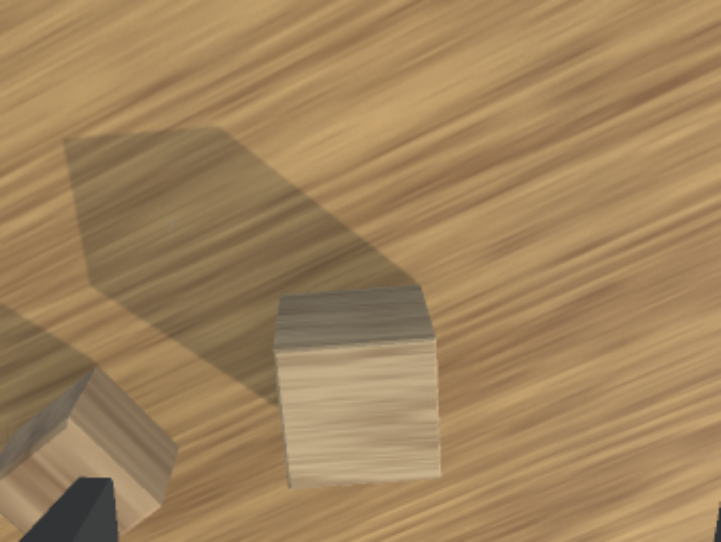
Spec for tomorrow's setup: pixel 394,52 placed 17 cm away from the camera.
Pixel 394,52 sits 21.8 cm from the camera.
